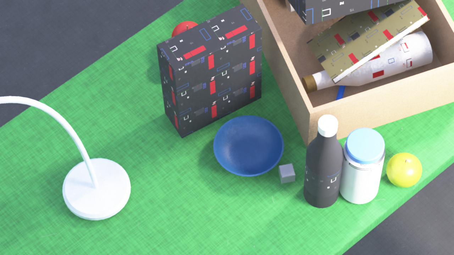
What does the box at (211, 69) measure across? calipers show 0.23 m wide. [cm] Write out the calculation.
Real span = 23.0 cm (from the question)
No estimate is needed, so the answer is 23.0 cm.
